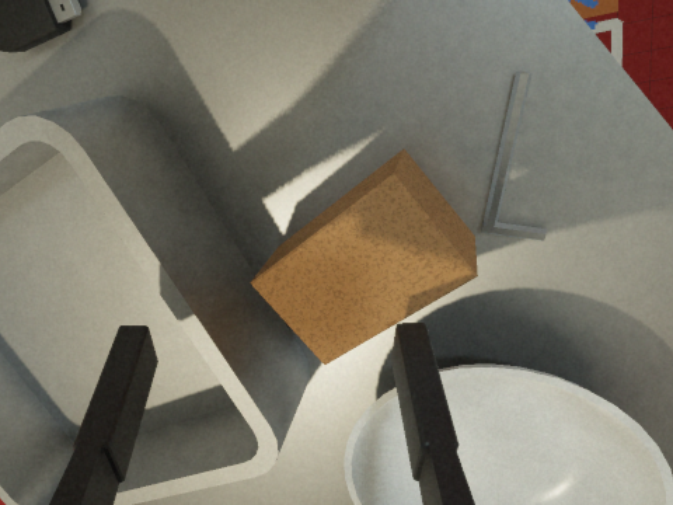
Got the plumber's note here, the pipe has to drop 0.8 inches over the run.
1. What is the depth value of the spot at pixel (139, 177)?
6.6 inches
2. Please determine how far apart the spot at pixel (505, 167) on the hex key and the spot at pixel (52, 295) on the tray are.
8.3 inches
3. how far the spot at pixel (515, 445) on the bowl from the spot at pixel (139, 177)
7.1 inches
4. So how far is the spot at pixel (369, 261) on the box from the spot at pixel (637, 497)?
5.2 inches
